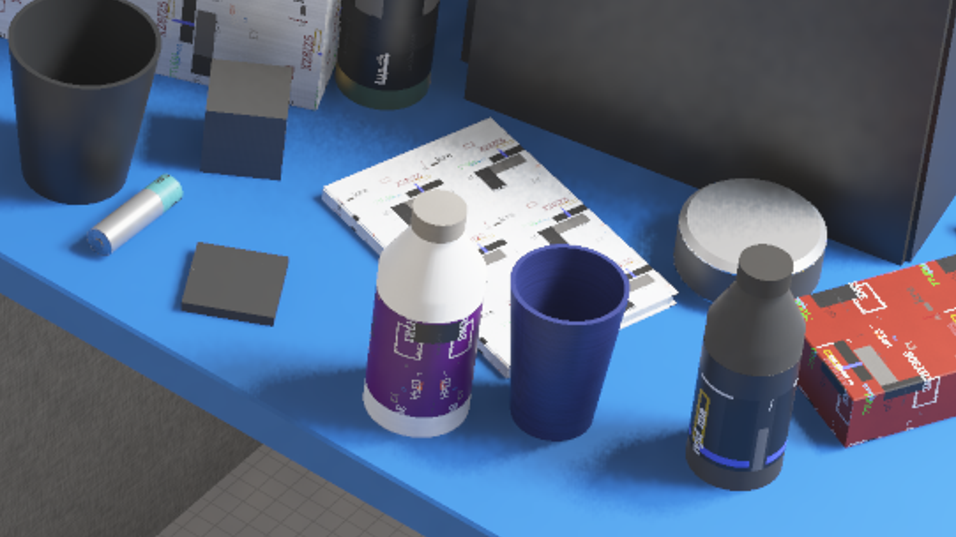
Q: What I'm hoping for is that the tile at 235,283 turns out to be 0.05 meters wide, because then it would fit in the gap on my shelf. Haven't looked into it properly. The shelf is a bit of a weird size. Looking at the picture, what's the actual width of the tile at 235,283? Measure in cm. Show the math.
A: Depth ≈ 371.6 cm
Edge pixels: (190, 276), (280, 291)
Size in the image = √((280 − 190)² + (291 − 276)²) = 91 px
Focal length ≈ 6570 px
Physical size = depth × size in the image / focal length = 371.6 × 91 / 6570 = 5.1 cm
